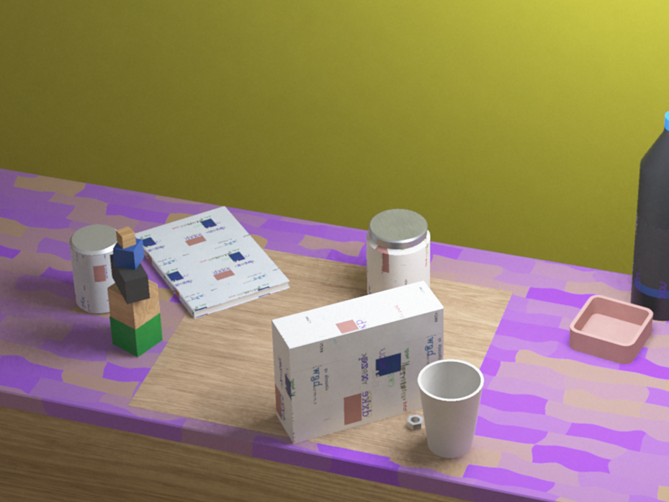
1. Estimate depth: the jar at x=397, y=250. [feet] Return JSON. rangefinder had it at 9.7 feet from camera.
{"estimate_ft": 9.7}
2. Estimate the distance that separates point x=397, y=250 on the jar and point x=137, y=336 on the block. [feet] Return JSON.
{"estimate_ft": 1.2}
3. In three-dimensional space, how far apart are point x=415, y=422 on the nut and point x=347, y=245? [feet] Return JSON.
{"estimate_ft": 1.4}
